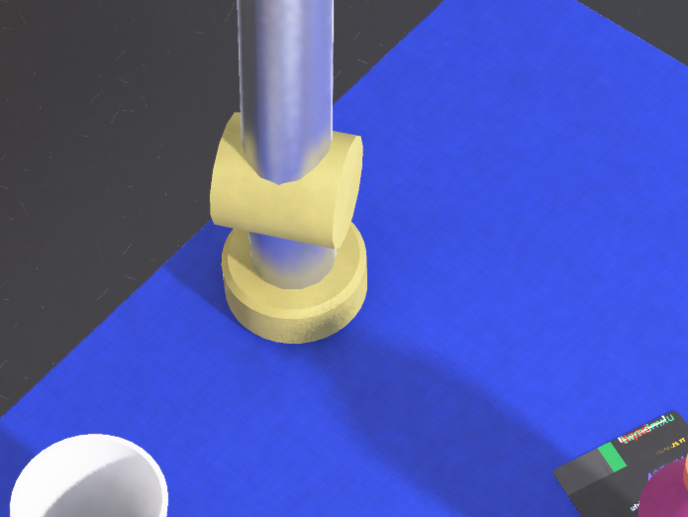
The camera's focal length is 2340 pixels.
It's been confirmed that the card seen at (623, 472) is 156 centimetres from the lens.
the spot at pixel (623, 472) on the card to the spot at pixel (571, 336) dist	11 centimetres.
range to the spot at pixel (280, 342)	162 centimetres.
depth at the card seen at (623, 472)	156 centimetres.
